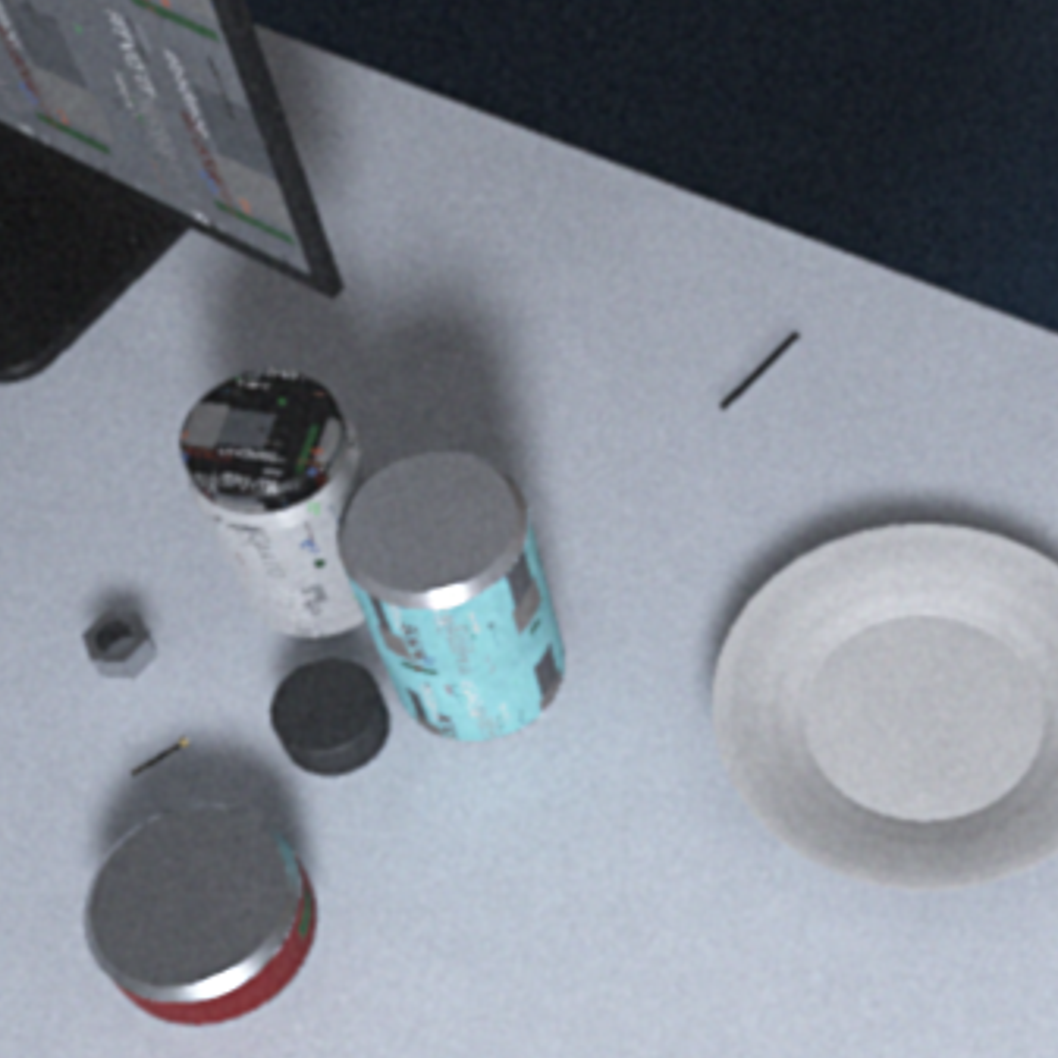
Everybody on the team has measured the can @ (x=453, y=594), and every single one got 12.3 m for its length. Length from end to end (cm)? 12.3 m can't be right. It looks like about 12.3 centimetres.
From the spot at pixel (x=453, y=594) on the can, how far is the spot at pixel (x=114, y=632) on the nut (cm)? Around 20.9 centimetres
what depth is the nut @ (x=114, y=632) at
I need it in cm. Around 82.4 centimetres
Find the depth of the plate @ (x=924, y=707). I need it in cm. Around 79.2 centimetres
